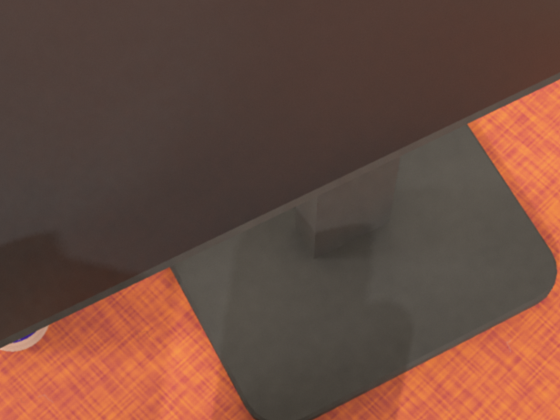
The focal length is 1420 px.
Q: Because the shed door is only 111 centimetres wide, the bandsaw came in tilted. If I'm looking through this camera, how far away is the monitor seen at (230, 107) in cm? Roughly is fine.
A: 65 centimetres
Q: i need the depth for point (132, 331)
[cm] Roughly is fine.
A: 89 centimetres
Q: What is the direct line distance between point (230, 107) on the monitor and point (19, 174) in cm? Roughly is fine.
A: 10 centimetres
